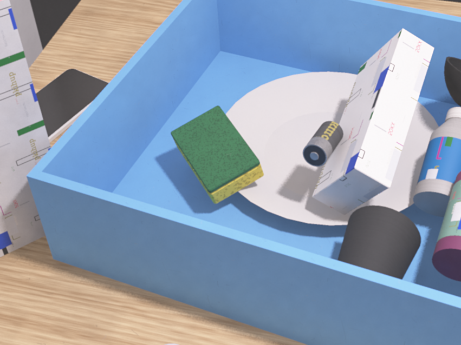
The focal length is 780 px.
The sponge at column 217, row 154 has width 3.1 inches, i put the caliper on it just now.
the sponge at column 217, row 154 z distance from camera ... 40.2 inches
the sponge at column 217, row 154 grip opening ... 3.1 inches
